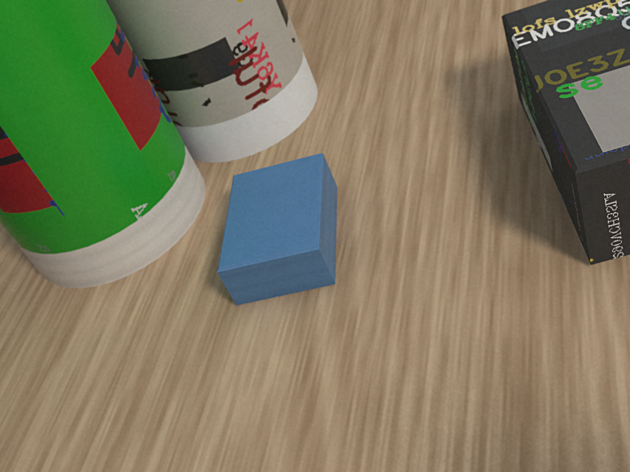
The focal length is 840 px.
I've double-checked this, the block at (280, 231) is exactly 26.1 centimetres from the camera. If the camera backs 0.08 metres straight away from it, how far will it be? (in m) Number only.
0.341

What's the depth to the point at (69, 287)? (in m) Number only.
0.306

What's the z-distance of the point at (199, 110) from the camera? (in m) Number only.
0.316

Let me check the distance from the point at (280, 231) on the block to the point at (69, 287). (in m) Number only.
0.092

